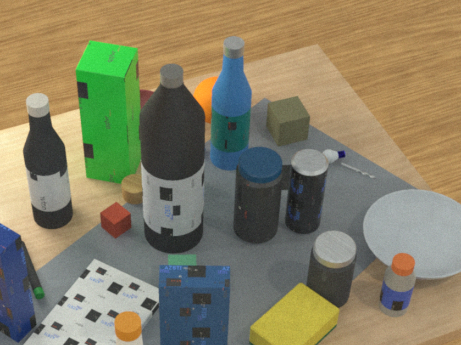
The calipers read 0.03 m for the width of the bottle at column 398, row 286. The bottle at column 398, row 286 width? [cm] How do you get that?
Actual span = 3.0 cm, as given
There's nothing to calculate: the width is 3.0 cm.
